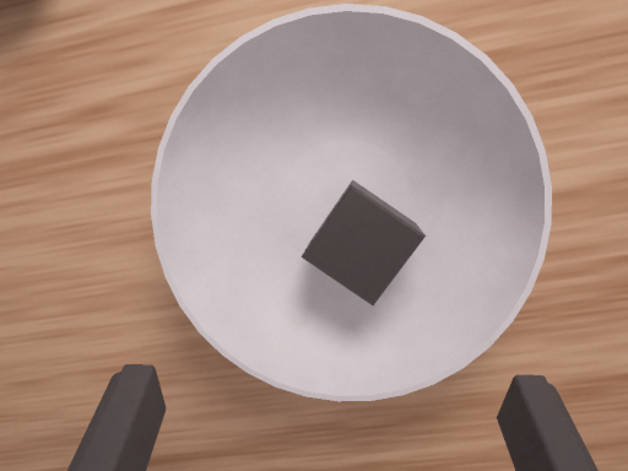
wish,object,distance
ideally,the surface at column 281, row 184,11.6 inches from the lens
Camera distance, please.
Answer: 10 inches.
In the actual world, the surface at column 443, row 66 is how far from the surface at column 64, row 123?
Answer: 8.6 inches.
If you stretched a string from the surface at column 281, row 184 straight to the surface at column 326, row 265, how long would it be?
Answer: 2.5 inches.
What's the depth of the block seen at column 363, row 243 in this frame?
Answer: 8.3 inches.
